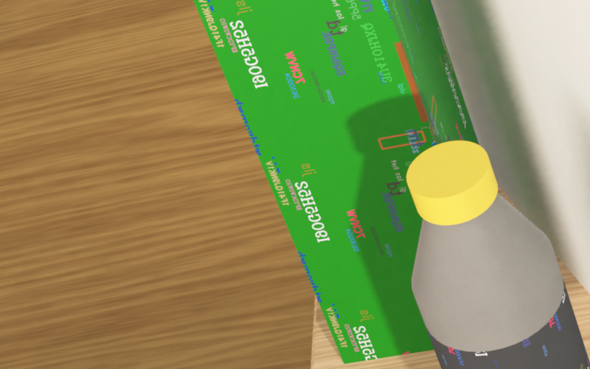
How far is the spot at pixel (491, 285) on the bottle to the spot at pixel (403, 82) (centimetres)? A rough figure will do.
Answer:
11 centimeters
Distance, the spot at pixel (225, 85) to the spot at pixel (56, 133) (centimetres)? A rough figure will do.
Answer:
18 centimeters
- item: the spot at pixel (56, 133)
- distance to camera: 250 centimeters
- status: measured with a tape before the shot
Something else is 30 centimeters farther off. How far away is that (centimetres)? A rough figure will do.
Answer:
280 centimeters
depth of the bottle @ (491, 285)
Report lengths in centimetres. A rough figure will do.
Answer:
87 centimeters
